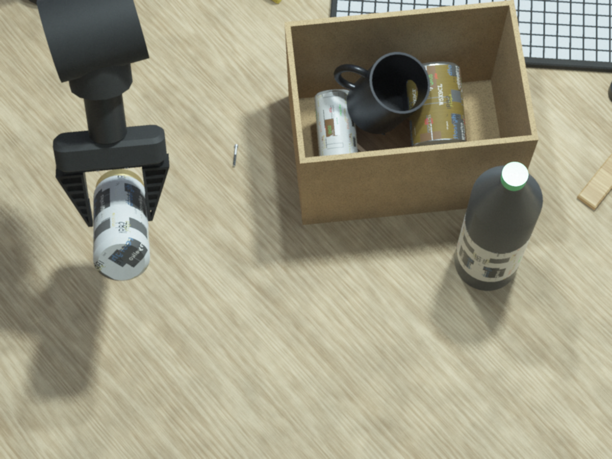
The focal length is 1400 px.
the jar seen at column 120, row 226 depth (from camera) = 1.66 m
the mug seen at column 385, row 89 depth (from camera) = 1.91 m
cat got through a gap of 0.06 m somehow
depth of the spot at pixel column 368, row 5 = 2.05 m
